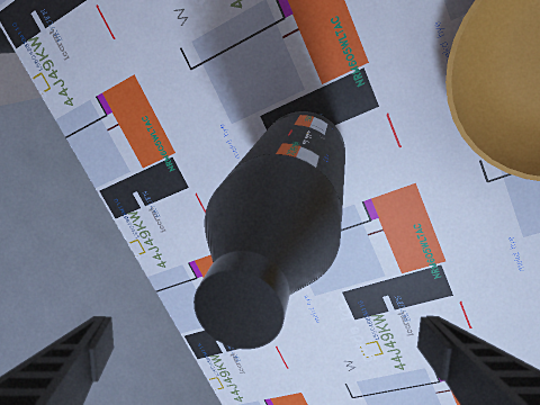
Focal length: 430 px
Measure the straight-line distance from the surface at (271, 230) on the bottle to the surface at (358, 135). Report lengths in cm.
about 17.2 cm
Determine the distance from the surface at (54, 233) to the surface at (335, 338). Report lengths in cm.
about 56.4 cm
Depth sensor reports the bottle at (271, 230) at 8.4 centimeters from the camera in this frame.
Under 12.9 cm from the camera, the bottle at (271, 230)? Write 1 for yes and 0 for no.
1
